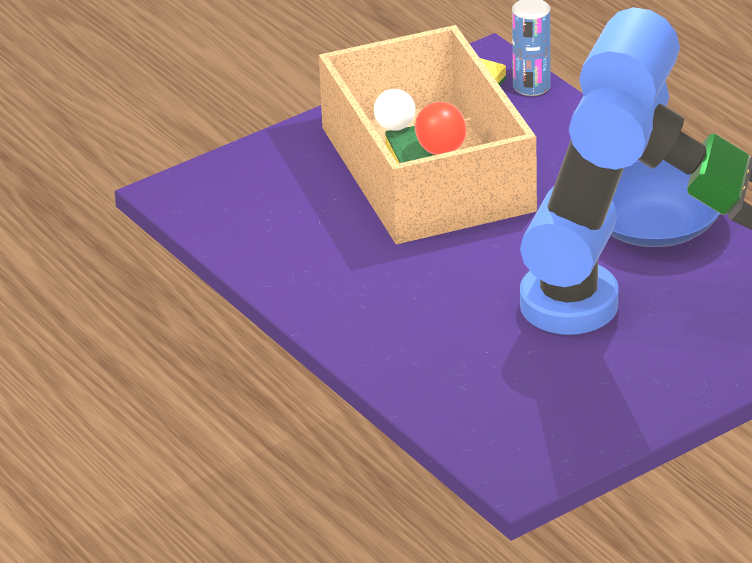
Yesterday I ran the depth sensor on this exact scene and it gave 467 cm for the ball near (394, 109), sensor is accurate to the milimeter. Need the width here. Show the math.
Depth = 467.0 cm (as stated)
Edges: (374, 109), (415, 109)
Apparent span = 415 - 374 = 41 px
Focal length ≈ 3460 px
Actual span = depth · apparent span / focal length = 467.0 · 41 / 3460 = 5.5 cm
